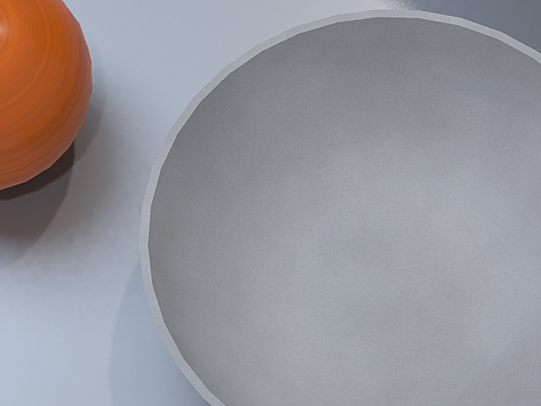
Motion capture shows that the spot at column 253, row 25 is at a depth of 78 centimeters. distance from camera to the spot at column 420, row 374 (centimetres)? 72.6 centimeters
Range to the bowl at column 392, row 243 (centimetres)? 74.4 centimeters
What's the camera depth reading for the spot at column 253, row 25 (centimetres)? 78 centimeters
